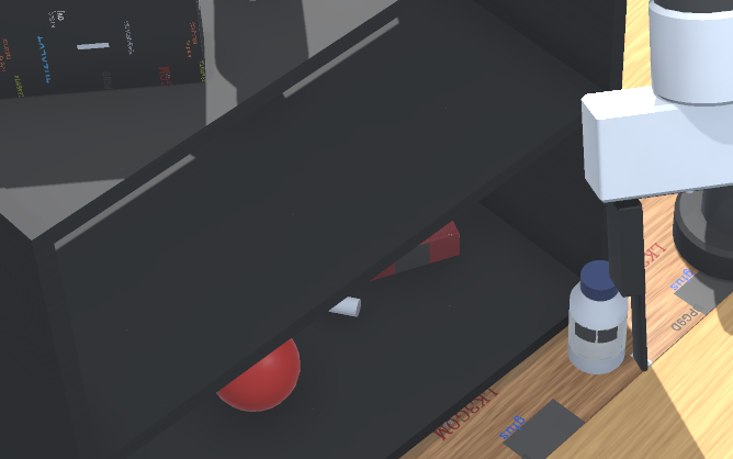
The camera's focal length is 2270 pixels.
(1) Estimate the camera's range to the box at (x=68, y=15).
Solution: The camera is separated from the box at (x=68, y=15) by 4.3 feet.
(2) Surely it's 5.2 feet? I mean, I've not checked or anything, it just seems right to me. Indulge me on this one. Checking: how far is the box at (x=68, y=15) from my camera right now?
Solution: The camera is separated from the box at (x=68, y=15) by 4.3 feet.
